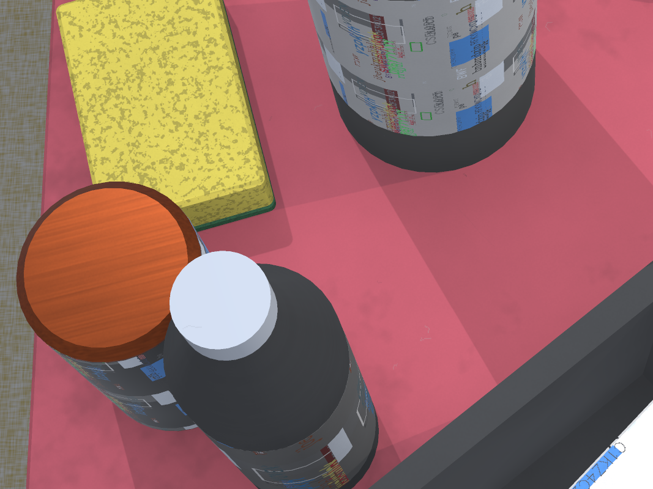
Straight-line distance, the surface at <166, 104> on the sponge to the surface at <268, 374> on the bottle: 21 cm.
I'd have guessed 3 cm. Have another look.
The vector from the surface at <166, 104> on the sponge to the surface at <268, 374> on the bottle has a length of 21 cm.
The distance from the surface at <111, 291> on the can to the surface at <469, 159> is 19 cm.
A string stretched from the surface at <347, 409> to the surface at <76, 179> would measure 21 cm.
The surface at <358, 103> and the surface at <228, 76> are 6 cm apart.
